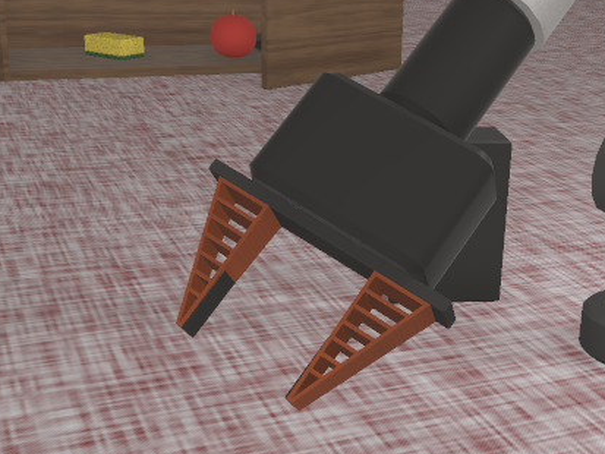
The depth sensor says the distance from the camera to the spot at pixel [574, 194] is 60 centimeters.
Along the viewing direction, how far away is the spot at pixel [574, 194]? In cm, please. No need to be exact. 60
